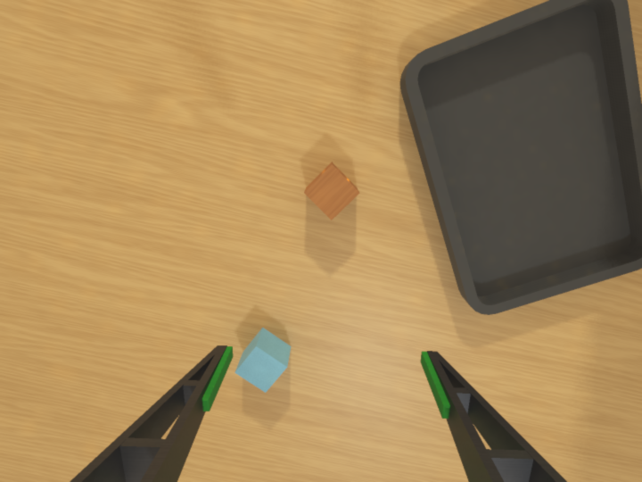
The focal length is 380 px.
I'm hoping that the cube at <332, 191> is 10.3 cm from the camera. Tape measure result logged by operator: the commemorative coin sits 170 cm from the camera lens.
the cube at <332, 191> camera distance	24.6 cm
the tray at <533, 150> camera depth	25.9 cm
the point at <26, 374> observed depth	32 cm
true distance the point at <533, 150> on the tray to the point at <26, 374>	43.8 cm
